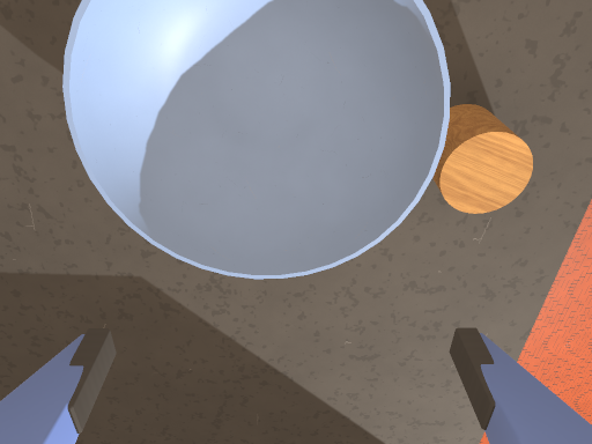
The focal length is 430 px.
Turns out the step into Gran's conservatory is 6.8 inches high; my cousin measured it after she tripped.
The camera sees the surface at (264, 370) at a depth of 16.8 inches.
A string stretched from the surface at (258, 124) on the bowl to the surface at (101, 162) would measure 4 inches.
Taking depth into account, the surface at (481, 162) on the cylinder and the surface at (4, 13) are 11.5 inches apart.
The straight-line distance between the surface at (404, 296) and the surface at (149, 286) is 8.6 inches.
